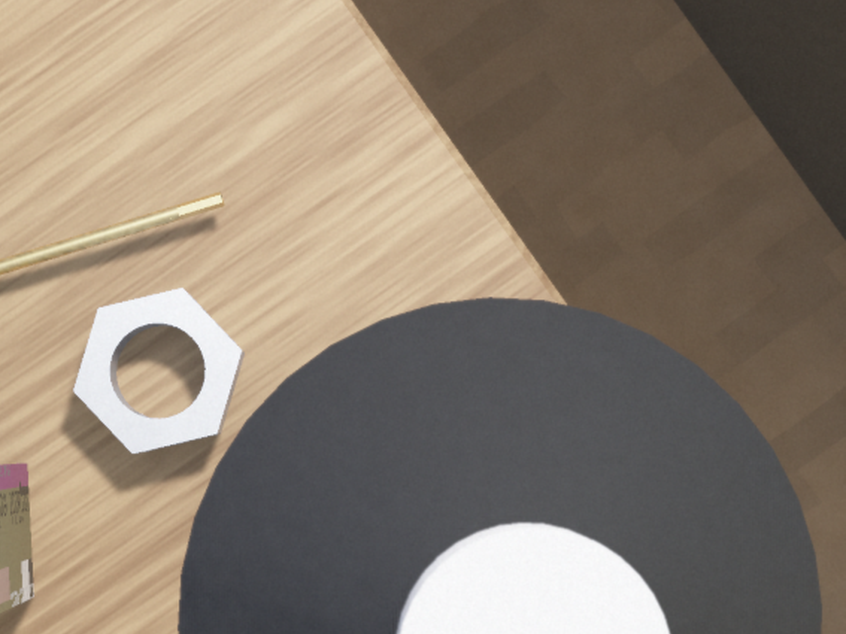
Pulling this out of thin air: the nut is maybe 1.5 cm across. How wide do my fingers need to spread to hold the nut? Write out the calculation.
Depth ≈ 59.9 cm
Edges: (75, 391), (242, 351)
Size in pixels = √((242 - 75)² + (391 - 351)²) = 172 px
Focal length ≈ 2800 px
Physical size = depth × size in pixels / focal length = 59.9 × 172 / 2800 = 3.7 cm
